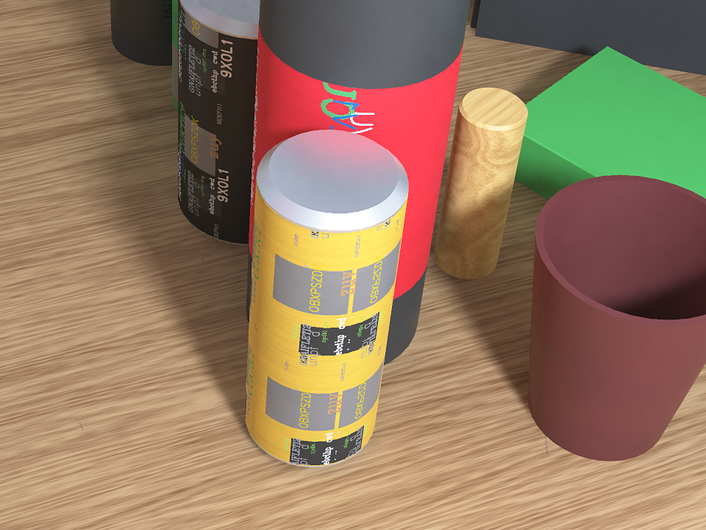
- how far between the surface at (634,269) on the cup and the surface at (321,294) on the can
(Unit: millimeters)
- 159 mm
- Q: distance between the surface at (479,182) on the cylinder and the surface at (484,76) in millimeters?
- 170 mm
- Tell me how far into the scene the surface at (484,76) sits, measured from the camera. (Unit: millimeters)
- 779 mm
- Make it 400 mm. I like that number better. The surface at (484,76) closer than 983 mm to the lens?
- yes
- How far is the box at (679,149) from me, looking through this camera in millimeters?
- 700 mm
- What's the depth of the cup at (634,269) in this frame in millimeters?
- 603 mm
